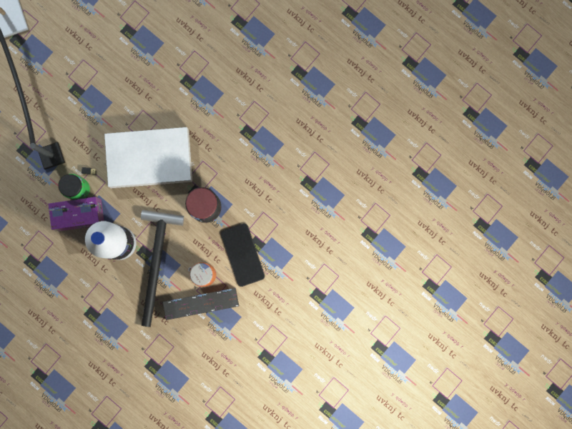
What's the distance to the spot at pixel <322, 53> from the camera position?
268 centimeters
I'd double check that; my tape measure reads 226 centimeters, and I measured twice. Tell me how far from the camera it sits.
226 centimeters
